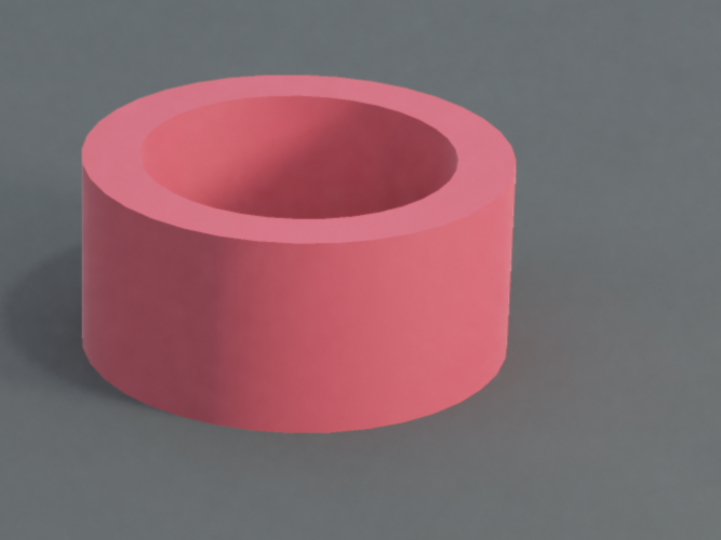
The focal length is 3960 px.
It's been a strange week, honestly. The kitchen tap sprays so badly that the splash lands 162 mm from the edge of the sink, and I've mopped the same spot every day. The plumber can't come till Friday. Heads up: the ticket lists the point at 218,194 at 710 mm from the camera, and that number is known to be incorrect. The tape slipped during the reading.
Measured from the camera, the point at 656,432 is 921 mm away.
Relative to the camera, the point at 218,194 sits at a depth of 982 mm.
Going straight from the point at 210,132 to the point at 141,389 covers 79 mm.
